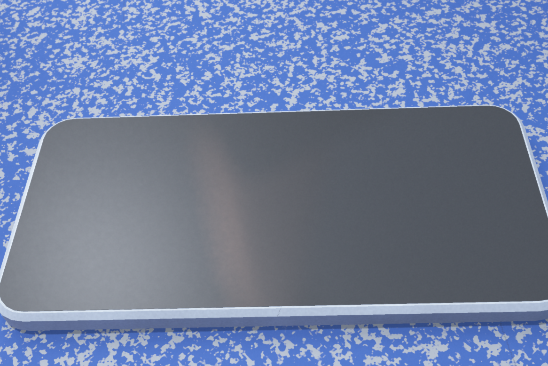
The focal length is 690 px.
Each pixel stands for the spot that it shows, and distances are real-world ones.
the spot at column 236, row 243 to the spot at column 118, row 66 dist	0.1m
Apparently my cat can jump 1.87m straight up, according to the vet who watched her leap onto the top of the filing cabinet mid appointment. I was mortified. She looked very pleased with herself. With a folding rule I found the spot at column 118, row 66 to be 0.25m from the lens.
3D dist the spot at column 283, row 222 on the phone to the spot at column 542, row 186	0.07m
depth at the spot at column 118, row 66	0.25m
